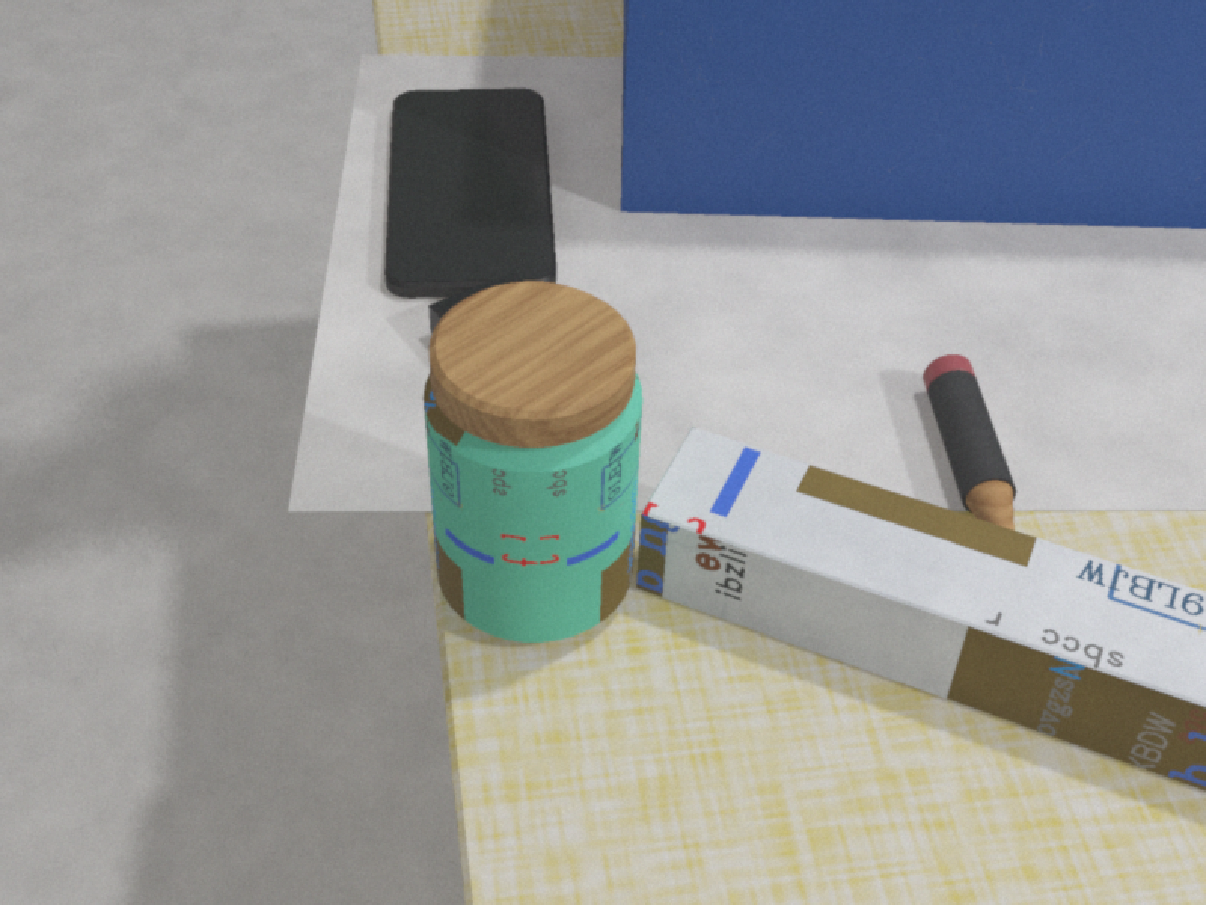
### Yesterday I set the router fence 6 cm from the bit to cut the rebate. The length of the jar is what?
about 11.3 cm

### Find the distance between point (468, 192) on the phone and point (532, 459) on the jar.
about 24.9 cm

